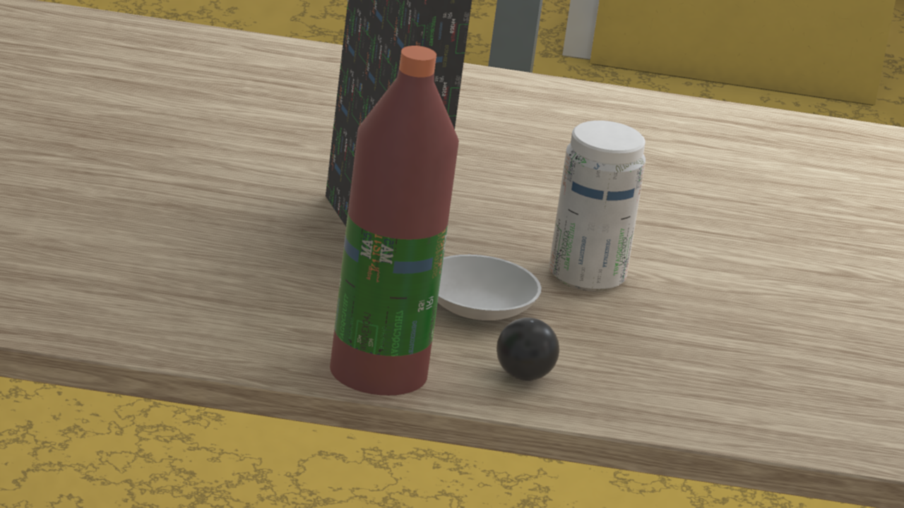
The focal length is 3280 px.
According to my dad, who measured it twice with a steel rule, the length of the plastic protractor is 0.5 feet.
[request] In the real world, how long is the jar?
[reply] About 0.5 feet.
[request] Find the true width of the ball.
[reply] About 0.2 feet.
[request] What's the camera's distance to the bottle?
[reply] About 9.3 feet.
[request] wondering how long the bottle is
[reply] About 1 foot.
